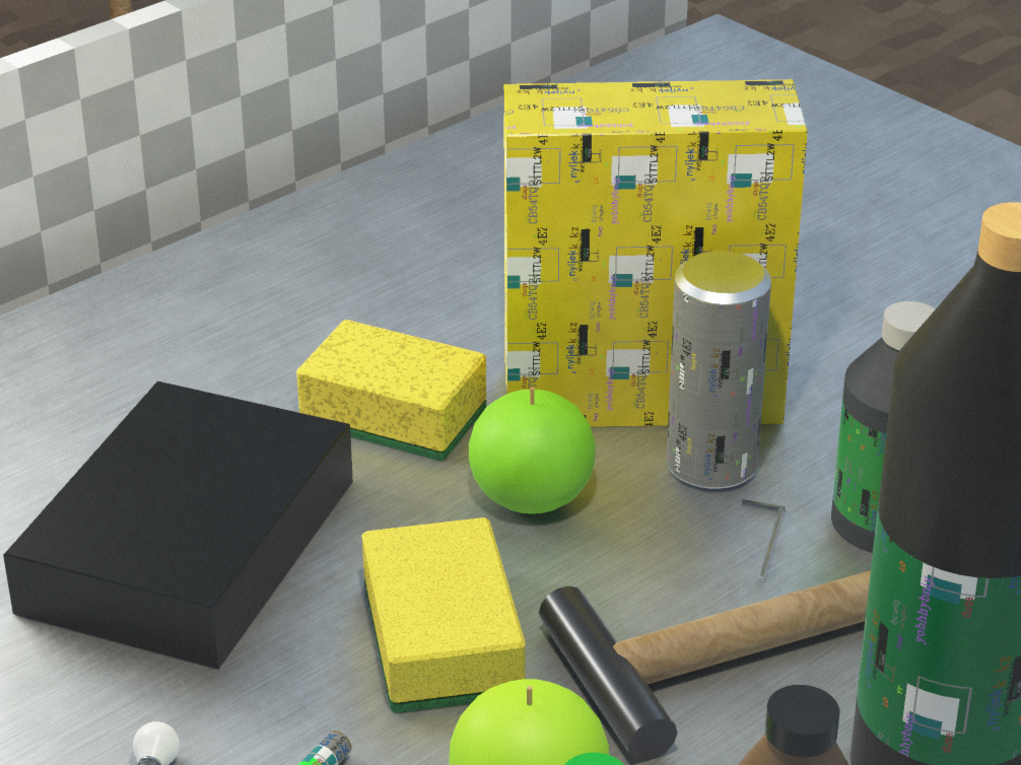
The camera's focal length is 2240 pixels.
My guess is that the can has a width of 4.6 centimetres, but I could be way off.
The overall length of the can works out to 14 centimetres.
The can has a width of 5.1 centimetres.
